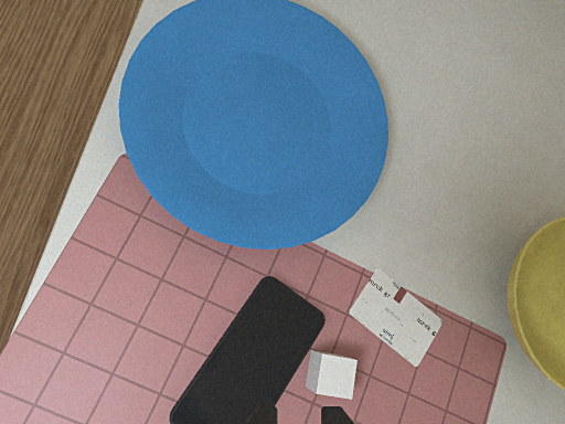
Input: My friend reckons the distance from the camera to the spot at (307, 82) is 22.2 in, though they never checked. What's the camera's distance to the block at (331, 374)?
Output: 14.4 in
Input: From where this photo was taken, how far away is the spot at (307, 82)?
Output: 17.7 in
